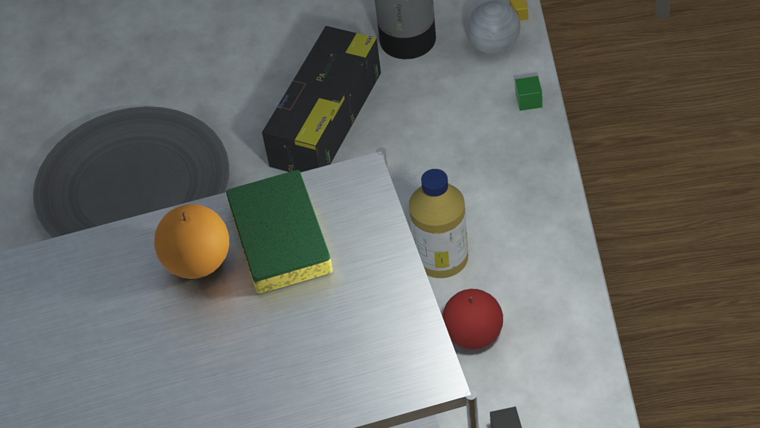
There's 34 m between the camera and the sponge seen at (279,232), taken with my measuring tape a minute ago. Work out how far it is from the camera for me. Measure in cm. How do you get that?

34 m can't be right, so I'll go by the picture.
Actual size ≈ 7.4 cm
Edges: (241, 243), (316, 219)
Size in the image = √((316 - 241)² + (243 - 219)²) = 79 px
Focal length ≈ 1560 px
Depth = focal length · actual size / size in the image = 1560 · 7.4 / 79 = 146.1 cm
